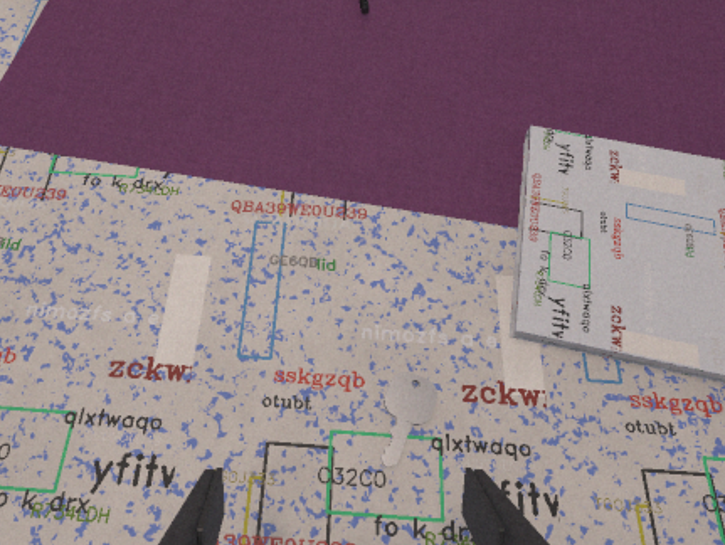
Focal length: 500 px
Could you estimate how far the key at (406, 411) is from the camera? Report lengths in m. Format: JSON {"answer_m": 0.23}
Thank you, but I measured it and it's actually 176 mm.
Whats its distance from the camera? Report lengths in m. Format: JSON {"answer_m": 0.176}
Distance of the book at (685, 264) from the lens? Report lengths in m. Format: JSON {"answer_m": 0.21}
